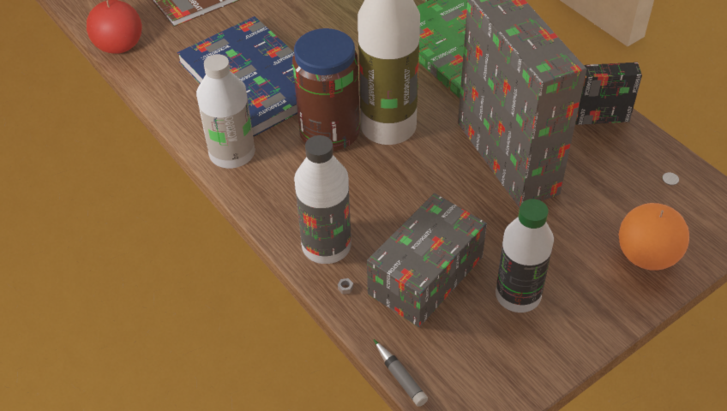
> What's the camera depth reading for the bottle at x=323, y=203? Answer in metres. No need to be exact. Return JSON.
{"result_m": 1.07}
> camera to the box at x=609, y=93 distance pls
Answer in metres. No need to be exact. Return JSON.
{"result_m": 1.26}
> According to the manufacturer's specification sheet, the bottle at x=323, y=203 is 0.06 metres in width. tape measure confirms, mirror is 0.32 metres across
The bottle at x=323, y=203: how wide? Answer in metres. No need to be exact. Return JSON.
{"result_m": 0.06}
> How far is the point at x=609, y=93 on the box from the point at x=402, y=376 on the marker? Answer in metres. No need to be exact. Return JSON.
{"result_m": 0.5}
